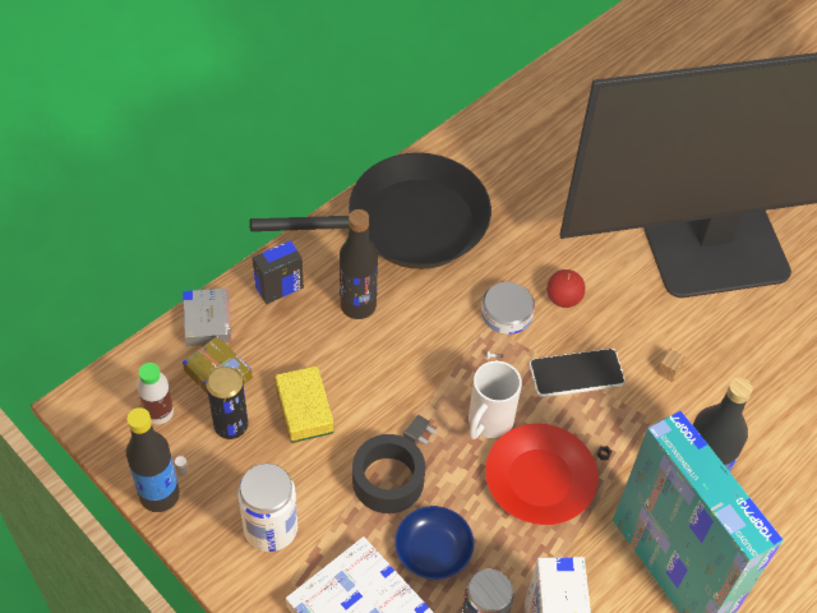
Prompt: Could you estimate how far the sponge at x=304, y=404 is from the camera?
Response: 2.02 m.

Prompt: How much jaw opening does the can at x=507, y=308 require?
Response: 0.08 m.

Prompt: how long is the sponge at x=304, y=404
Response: 0.11 m.

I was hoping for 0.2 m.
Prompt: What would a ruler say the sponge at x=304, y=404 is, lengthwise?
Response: 0.11 m.

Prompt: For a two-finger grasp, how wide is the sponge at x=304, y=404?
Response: 0.07 m.

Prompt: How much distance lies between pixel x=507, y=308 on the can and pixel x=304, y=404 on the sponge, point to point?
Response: 0.37 m.

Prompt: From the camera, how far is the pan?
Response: 2.28 m.

